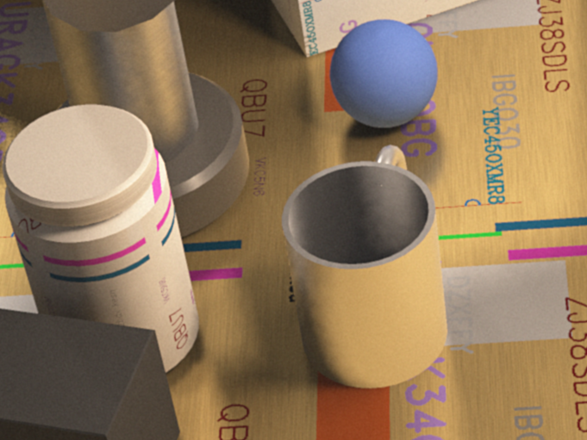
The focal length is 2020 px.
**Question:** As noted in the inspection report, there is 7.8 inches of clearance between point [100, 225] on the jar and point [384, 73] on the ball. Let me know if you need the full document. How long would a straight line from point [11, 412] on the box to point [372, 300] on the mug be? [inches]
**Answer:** roughly 6.2 inches

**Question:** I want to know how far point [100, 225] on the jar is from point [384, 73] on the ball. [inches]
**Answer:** 7.8 inches

